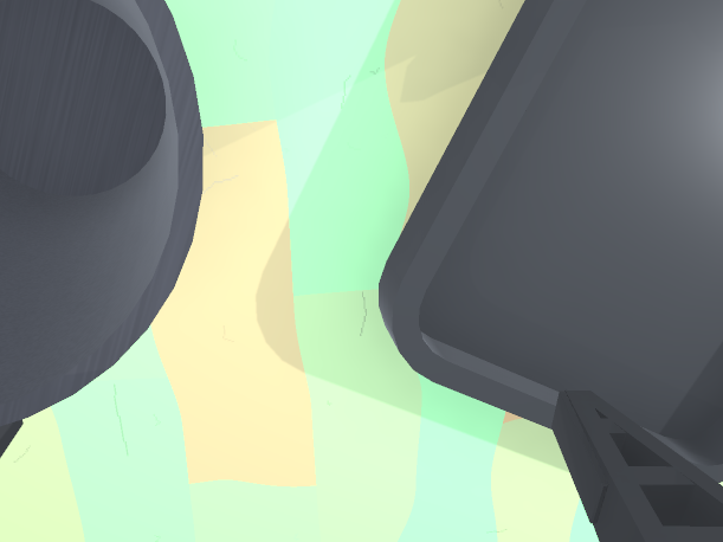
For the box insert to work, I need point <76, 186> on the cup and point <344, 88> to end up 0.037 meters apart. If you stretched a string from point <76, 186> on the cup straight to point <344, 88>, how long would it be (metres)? 0.076
